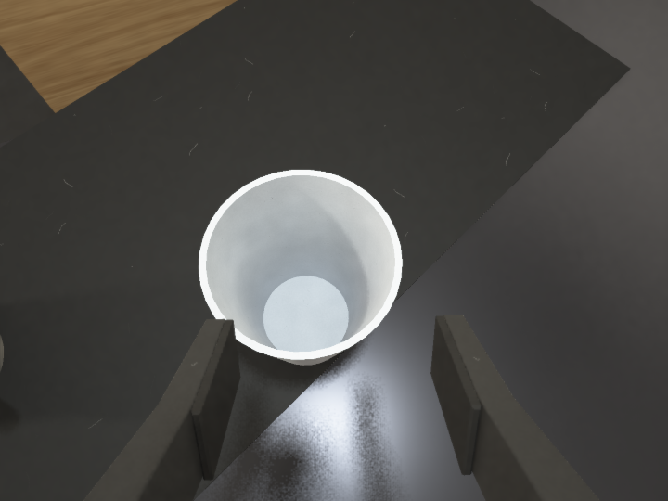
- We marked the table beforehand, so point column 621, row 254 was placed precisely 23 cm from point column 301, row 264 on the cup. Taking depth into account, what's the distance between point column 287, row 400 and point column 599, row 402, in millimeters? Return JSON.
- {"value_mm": 197}
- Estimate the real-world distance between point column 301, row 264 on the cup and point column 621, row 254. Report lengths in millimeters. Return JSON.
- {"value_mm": 230}
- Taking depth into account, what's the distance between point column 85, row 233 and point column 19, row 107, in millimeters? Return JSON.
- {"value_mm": 1302}
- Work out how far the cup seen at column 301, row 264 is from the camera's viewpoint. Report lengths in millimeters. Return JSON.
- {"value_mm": 293}
